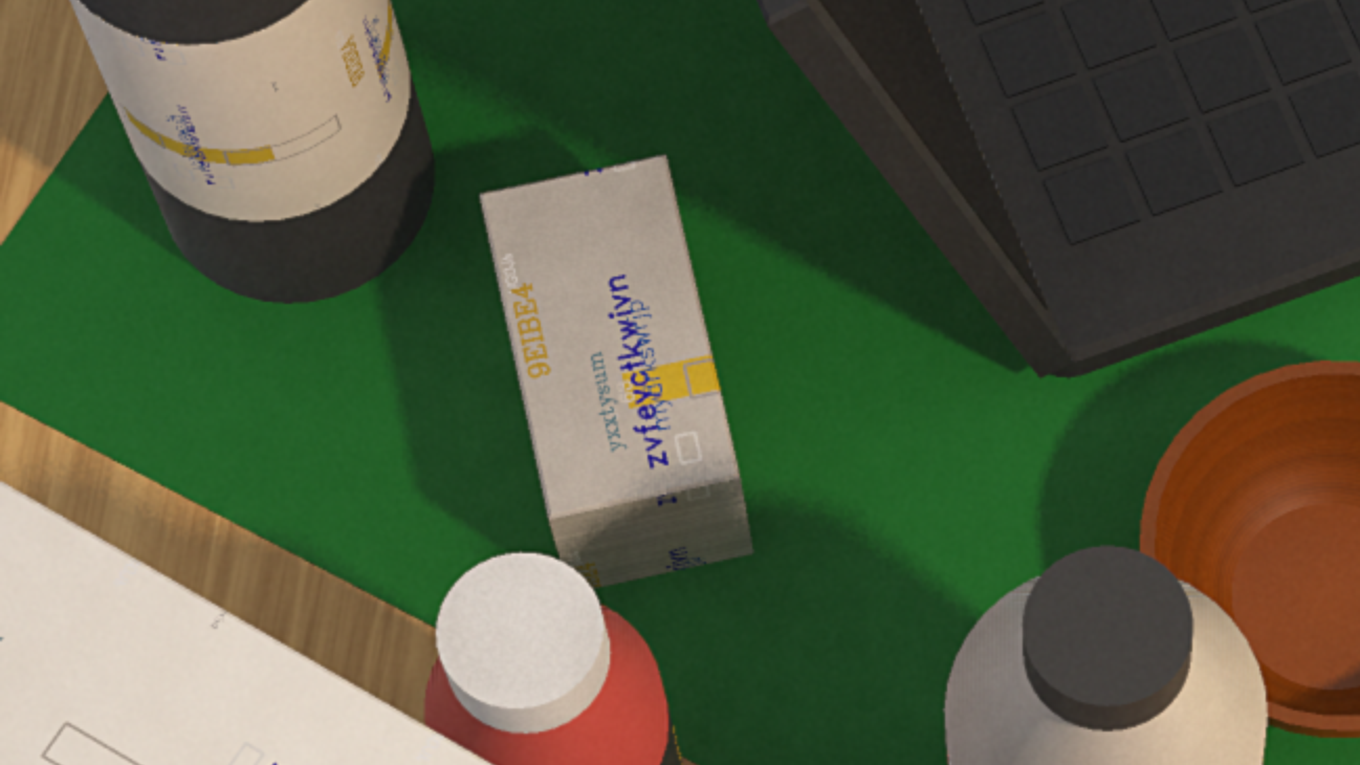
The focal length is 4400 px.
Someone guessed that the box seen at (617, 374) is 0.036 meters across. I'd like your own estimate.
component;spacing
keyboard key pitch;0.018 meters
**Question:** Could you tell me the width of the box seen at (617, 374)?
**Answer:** 0.04 meters

